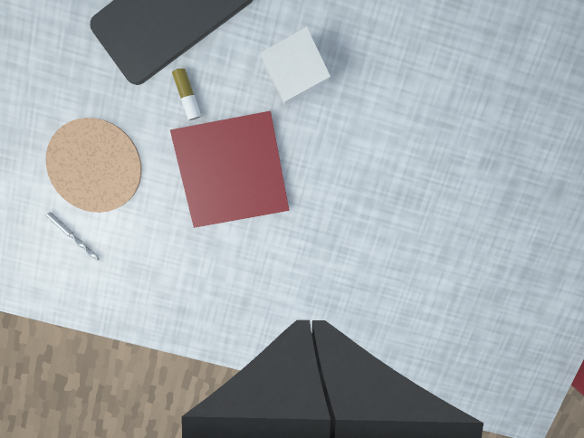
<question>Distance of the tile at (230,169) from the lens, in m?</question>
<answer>0.417</answer>
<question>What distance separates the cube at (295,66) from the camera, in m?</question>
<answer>0.359</answer>
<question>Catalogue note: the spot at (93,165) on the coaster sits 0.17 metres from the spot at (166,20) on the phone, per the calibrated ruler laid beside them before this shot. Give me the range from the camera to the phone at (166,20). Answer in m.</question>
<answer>0.388</answer>
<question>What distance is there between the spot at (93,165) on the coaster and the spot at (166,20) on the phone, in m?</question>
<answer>0.17</answer>
